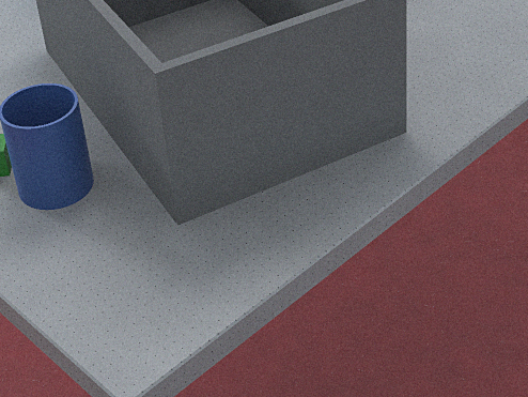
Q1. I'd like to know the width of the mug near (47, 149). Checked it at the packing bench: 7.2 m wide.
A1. Roughly 7.2 centimeters. The 7.2 m figure must have the wrong number or unit.

